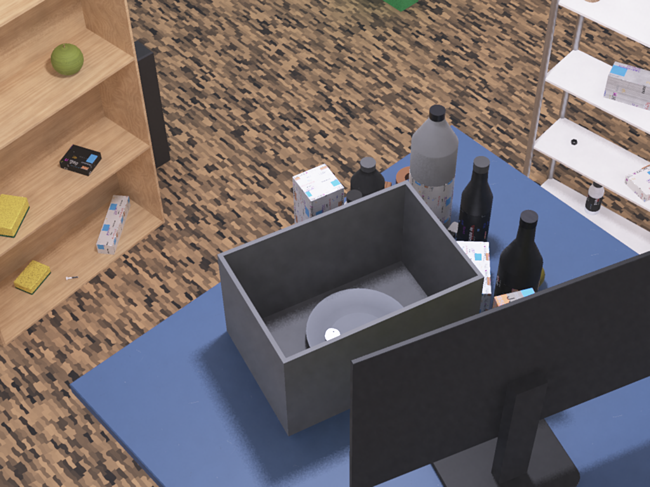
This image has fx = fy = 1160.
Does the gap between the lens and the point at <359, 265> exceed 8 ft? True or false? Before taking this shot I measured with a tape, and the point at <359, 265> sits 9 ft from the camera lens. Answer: true
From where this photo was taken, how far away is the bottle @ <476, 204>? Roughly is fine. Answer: 9 ft
